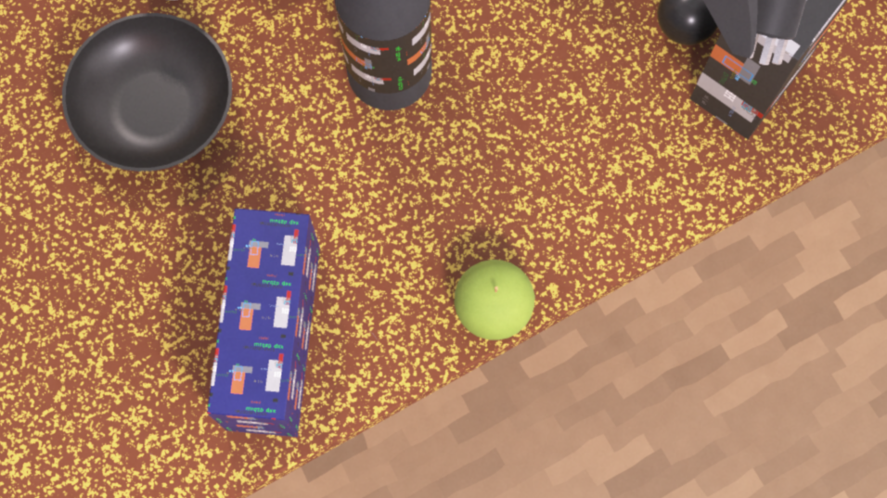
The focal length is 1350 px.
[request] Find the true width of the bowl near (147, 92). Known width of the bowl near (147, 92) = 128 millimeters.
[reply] 128 millimeters.
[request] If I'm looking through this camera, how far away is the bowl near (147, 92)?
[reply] About 1054 millimeters.
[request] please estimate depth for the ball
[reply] About 1026 millimeters.
